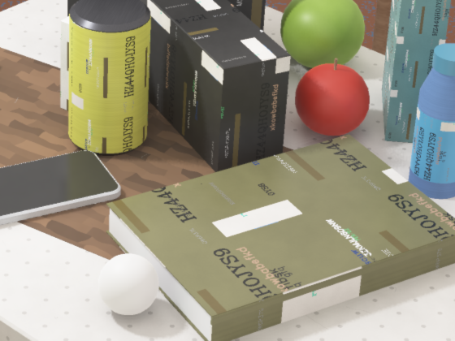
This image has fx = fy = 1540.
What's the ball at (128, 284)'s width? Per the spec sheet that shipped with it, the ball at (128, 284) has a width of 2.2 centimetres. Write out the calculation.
Actual size ~ 2.2 cm, as given
There's nothing to calculate: the width is 2.2 cm.
